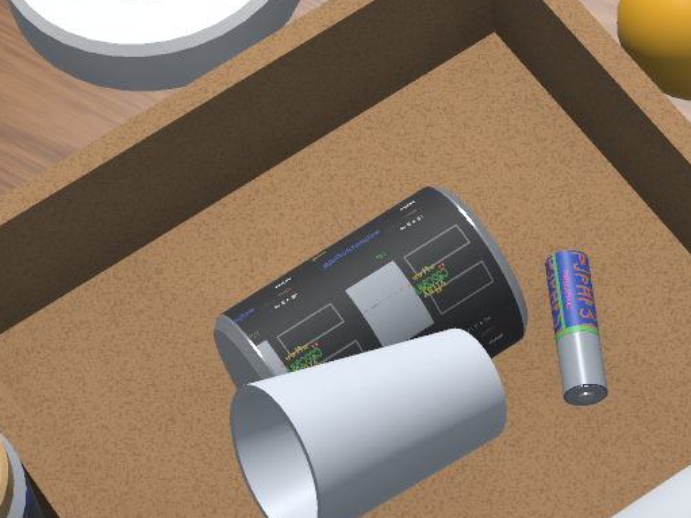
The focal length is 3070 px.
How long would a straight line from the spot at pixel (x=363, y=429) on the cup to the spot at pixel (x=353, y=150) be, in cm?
approx. 21.8 cm

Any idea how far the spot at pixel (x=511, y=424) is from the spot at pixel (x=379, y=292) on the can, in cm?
approx. 9 cm

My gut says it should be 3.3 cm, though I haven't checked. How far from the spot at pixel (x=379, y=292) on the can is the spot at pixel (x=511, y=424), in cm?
approx. 9 cm

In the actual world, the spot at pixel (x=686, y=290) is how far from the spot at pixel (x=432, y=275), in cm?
approx. 12.8 cm

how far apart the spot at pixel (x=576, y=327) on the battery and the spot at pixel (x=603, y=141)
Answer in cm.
approx. 9.6 cm

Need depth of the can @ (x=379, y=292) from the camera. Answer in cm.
approx. 121.7 cm

